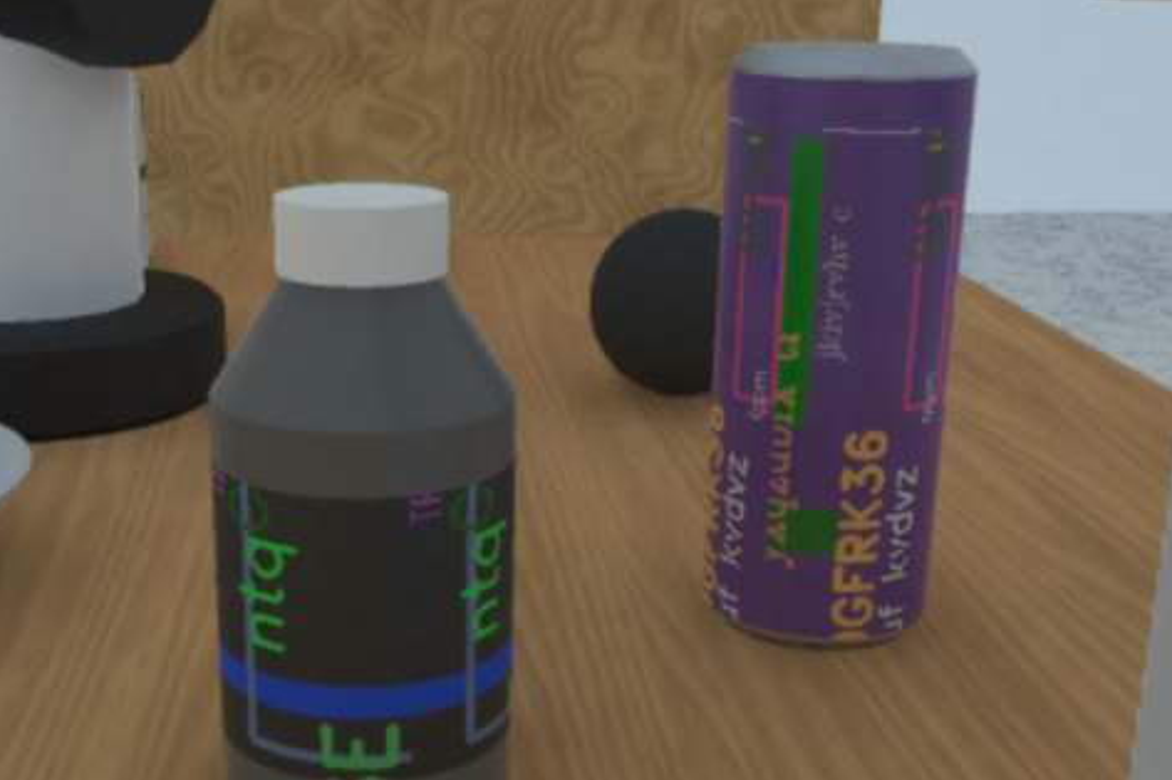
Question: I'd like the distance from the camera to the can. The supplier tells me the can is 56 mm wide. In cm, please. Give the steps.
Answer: True span = 5.6 cm (given)
Endpoints: (717, 338), (949, 351)
Span in the image = √((949 − 717)² + (351 − 338)²) = 232 px
Focal length ≈ 1660 px
Distance = focal length × true span ÷ span in the image = 1660 × 5.6 ÷ 232 = 40.1 cm
